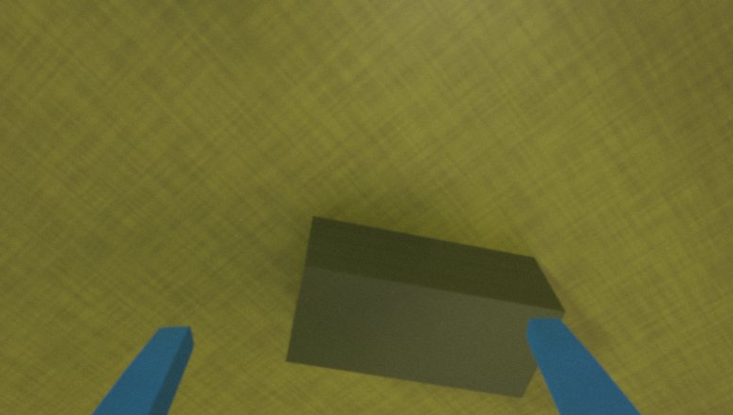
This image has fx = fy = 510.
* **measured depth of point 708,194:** 20.8 centimeters
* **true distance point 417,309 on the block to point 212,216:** 9.1 centimeters
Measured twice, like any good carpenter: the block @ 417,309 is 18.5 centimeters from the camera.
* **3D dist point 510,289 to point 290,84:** 11.1 centimeters
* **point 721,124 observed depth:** 19.4 centimeters
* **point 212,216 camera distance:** 20.8 centimeters
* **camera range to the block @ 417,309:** 18.5 centimeters
